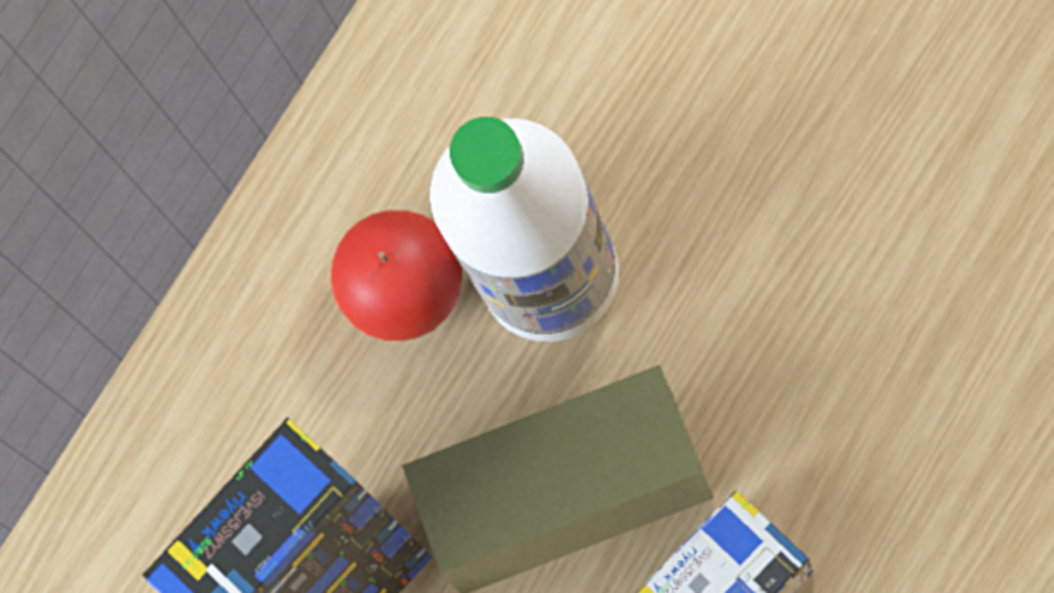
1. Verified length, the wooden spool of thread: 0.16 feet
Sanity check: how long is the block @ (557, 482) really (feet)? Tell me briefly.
Approximately 0.4 feet.
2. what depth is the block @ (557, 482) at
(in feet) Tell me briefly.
Roughly 4.7 feet from the viewpoint.
